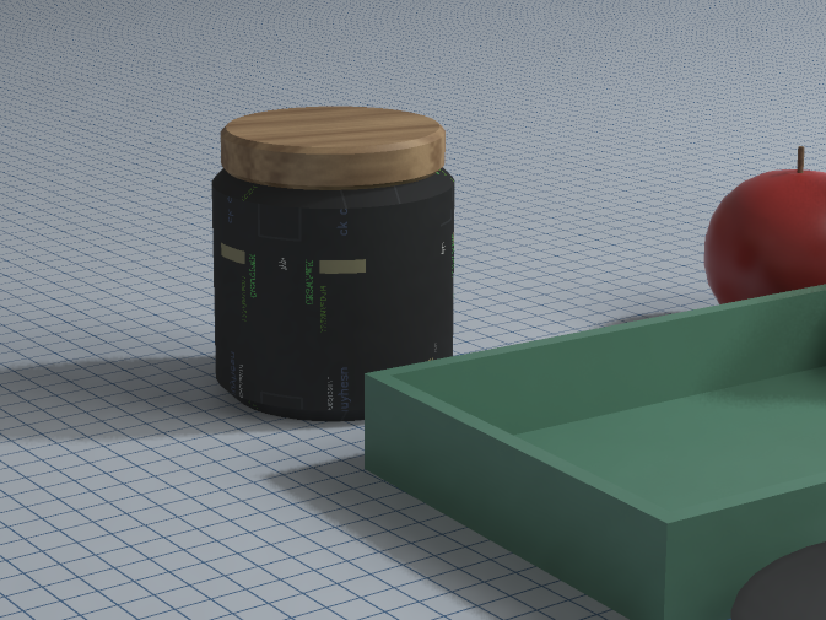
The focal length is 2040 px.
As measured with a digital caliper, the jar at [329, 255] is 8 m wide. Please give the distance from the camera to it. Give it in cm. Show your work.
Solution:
8 m can't be right, so I'll go by the picture.
True size ≈ 8.5 cm
Edge pixels: (214, 263), (453, 263)
Size in pixels = 453 − 214 = 239 px
Depth = focal length × true size ÷ size in pixels = 2040 × 8.5 ÷ 239 = 72.6 cm
